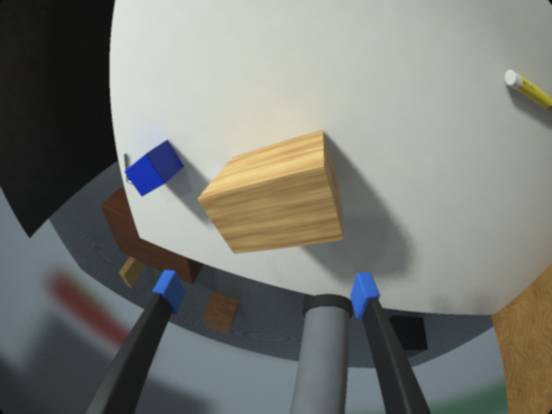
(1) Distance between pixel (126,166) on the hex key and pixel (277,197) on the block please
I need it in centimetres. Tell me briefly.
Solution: approx 23.1 cm
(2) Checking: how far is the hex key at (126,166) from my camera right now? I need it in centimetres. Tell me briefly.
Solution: Close to 23.4 cm.
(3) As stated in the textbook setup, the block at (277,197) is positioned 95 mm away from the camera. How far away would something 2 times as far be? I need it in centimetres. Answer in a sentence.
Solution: It works out to 19 cm.
